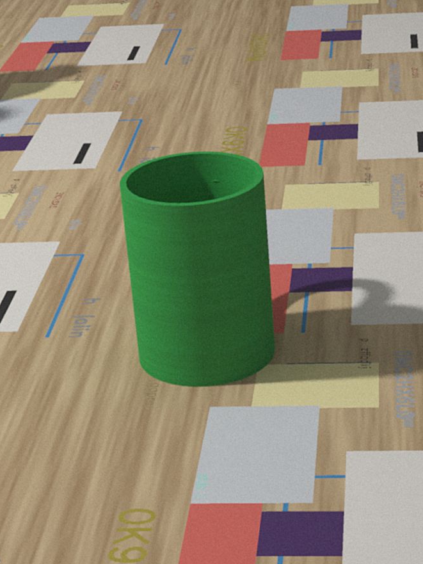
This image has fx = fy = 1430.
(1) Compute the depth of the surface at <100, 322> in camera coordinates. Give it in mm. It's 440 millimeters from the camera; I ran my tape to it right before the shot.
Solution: That's given as 440 millimeters.
